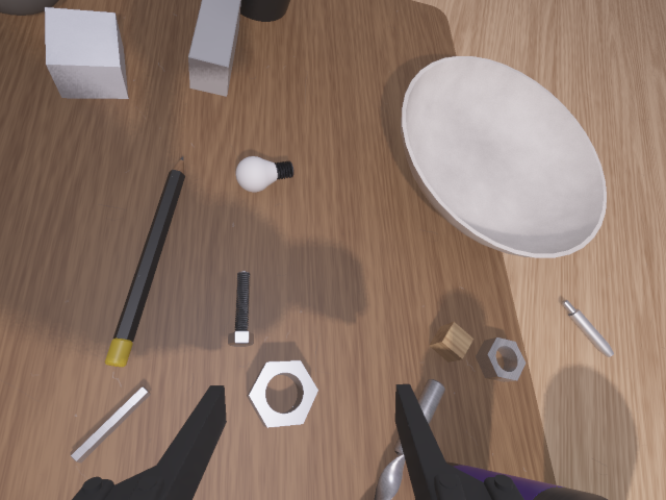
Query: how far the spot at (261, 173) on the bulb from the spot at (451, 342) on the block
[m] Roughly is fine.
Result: About 0.16 m
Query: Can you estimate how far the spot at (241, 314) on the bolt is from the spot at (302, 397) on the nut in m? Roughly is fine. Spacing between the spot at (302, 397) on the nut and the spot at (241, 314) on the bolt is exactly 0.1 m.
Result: 0.1 m
